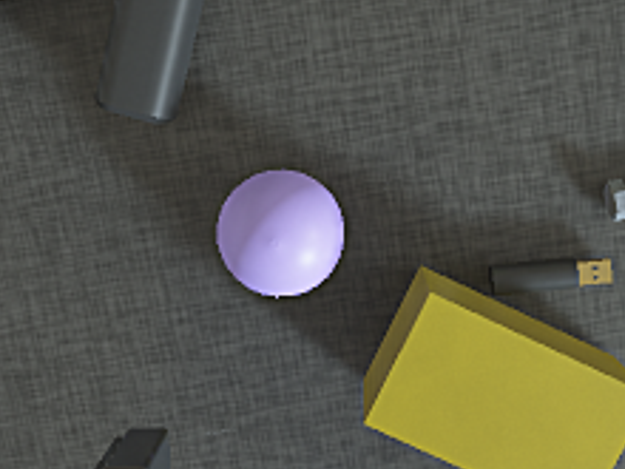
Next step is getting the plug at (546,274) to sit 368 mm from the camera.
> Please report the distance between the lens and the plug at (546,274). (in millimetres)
~305 mm.
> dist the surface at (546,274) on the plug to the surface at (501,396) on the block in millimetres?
~50 mm.
